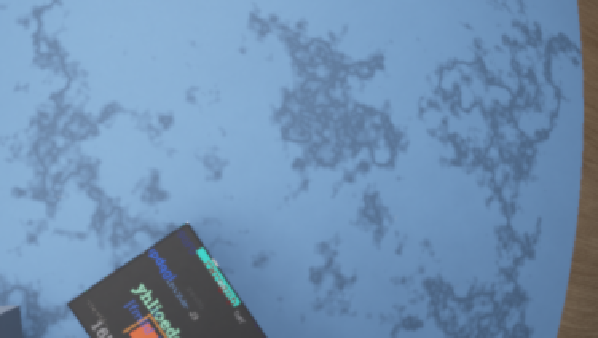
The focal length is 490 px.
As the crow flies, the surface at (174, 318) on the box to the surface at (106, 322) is 2.2 cm.
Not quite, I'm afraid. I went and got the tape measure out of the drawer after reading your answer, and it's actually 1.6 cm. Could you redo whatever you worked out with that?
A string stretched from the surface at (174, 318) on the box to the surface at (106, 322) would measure 1.6 cm.
